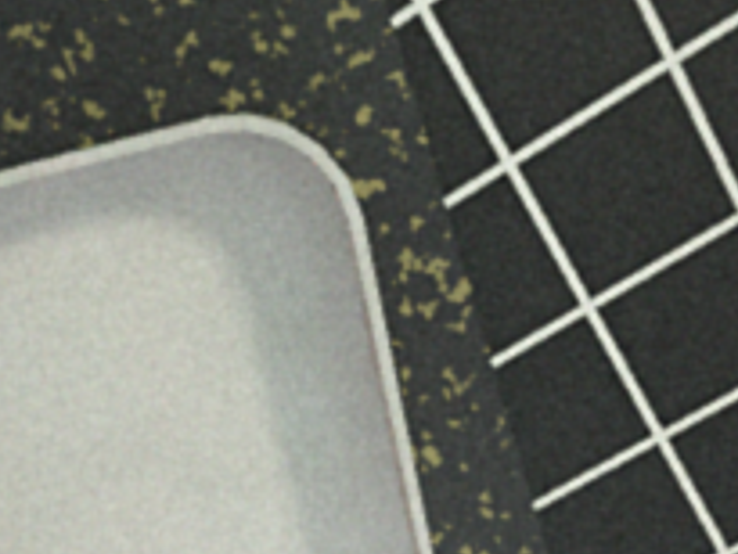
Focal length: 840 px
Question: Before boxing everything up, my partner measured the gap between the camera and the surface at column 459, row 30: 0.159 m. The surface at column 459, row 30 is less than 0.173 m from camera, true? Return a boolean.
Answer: True

